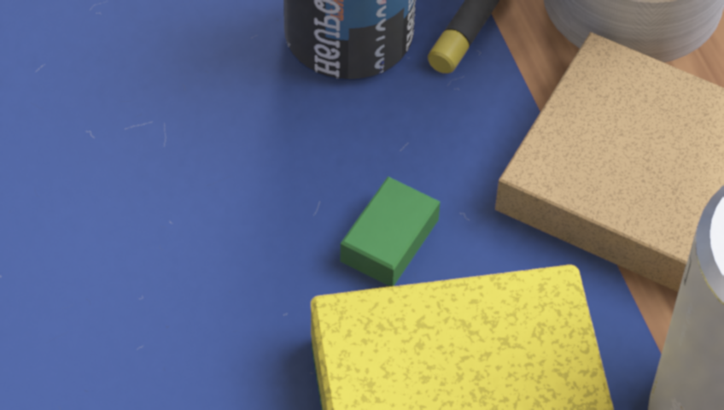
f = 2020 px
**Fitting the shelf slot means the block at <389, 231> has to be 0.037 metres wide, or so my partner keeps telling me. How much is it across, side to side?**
0.026 metres

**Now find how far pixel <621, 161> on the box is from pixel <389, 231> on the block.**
0.093 metres

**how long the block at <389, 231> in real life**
0.038 metres

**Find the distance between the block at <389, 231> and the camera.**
0.762 metres

